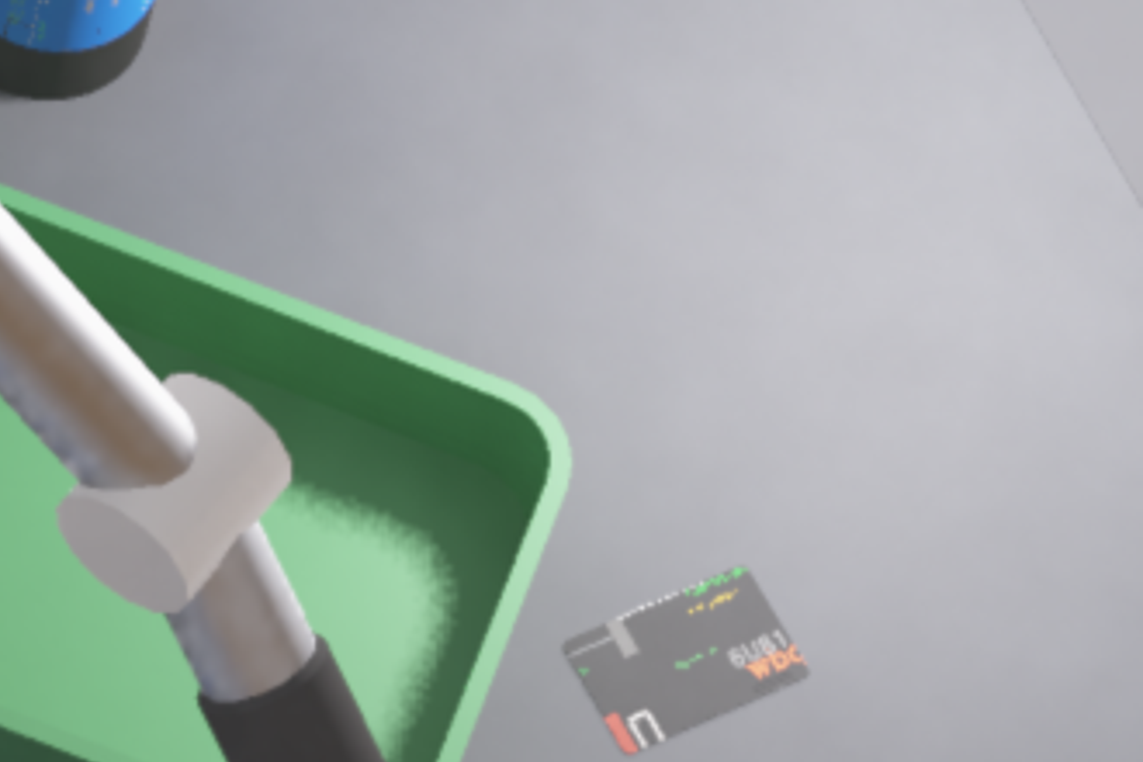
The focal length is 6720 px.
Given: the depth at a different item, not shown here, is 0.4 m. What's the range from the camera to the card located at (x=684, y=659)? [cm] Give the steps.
Actual size ≈ 8.5 cm
Opposite edges: (594, 699), (778, 618)
Apparent size = √((778 − 594)² + (699 − 618)²) = 201 px
Depth = focal length × actual size ÷ apparent size = 6720 × 8.5 ÷ 201 = 284.2 cm
